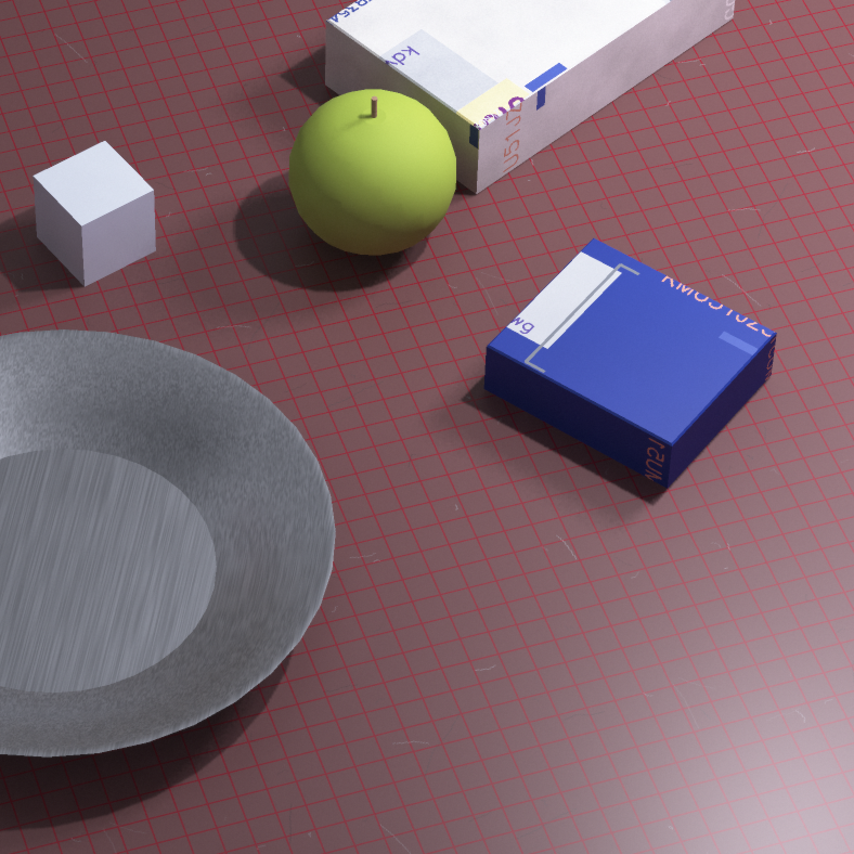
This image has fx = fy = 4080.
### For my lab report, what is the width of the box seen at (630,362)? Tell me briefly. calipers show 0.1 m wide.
0.1 m wide.

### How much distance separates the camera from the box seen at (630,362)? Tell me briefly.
It's 1.7 m away.

